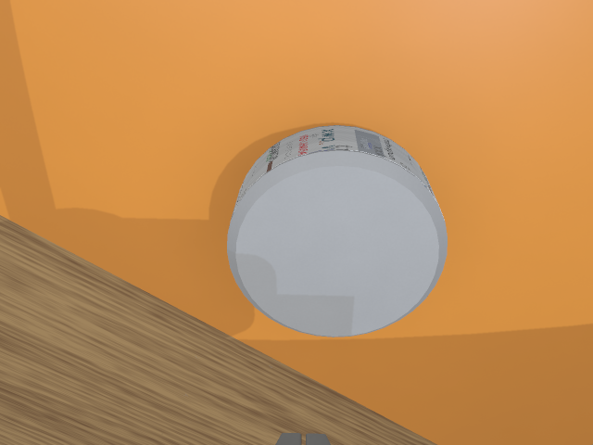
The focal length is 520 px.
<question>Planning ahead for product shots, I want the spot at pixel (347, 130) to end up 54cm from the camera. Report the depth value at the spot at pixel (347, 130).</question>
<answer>The spot at pixel (347, 130) sits 19.9cm from the camera.</answer>
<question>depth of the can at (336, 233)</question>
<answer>The scene depth at the can at (336, 233) is 19.2cm.</answer>
